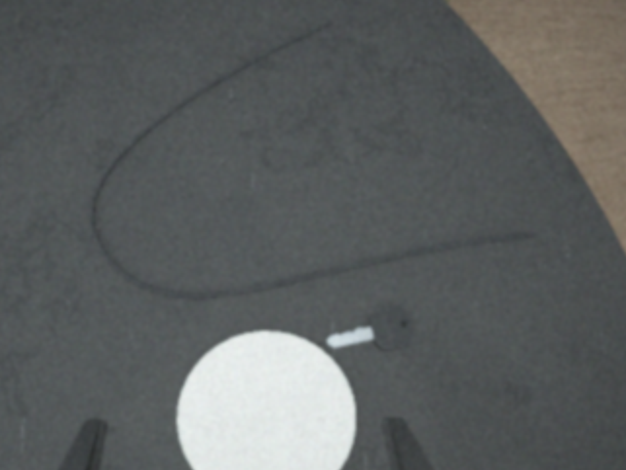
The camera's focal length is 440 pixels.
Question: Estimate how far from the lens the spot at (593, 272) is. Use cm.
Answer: about 29.9 centimetres

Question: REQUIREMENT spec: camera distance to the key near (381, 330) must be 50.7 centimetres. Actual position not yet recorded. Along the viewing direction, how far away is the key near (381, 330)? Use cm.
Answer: about 25.7 centimetres

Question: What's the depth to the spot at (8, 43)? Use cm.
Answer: about 35.1 centimetres

